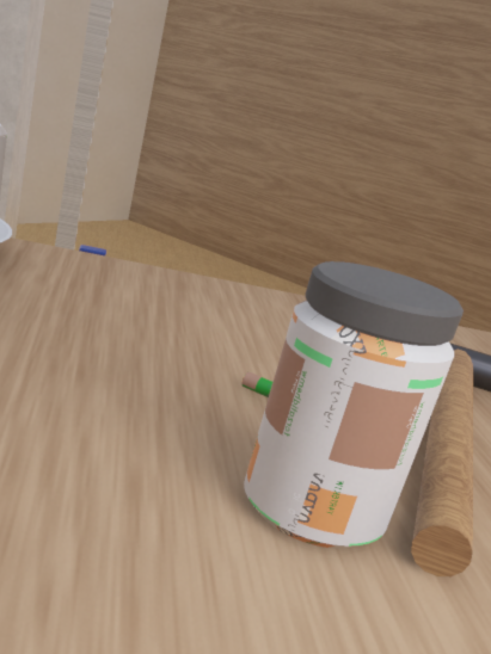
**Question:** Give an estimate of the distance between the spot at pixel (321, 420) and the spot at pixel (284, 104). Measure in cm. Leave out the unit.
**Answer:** 350

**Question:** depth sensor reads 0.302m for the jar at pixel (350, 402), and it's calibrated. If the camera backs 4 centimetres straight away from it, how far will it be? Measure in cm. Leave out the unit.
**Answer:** 34.2

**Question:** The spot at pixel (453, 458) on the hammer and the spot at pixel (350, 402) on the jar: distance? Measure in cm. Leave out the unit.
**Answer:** 11.9

